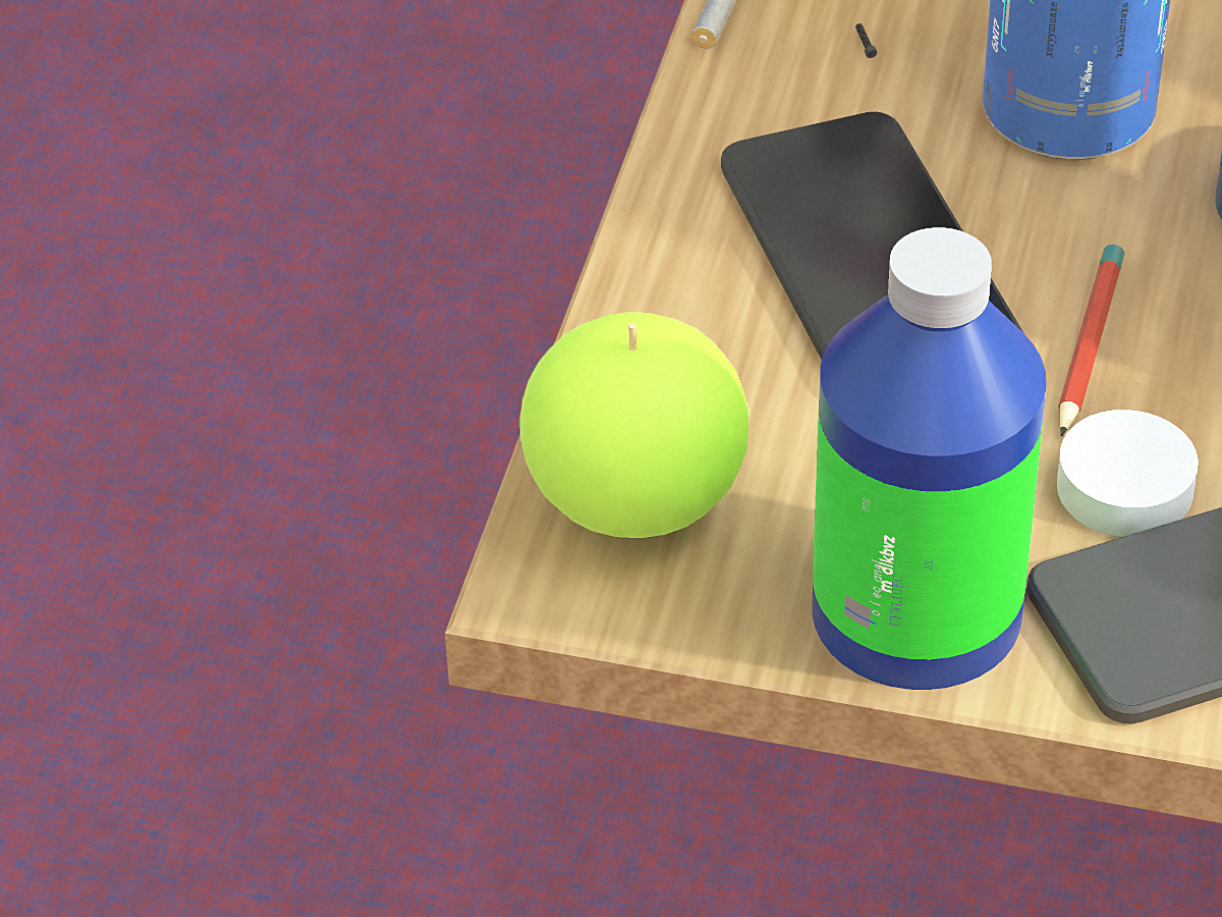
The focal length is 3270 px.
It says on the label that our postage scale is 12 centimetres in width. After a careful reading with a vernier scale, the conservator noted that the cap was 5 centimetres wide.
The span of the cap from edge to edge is 5 centimetres.
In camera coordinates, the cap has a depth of 120 centimetres.
